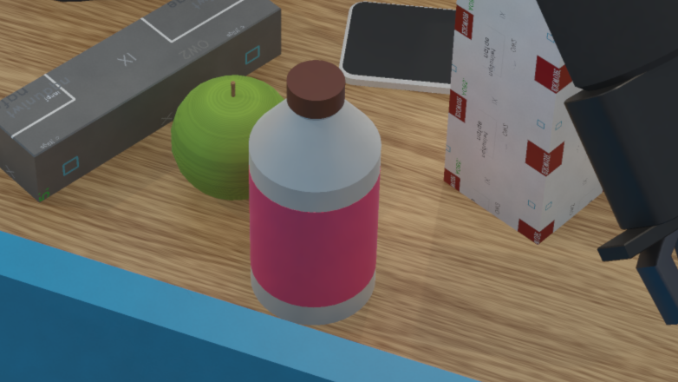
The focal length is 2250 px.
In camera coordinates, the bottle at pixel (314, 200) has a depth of 45.6 inches.
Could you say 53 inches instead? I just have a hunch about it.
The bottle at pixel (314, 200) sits 45.6 inches from the camera.
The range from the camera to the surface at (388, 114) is 52.9 inches.
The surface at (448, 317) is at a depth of 48.6 inches.
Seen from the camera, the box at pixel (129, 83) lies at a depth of 51.2 inches.
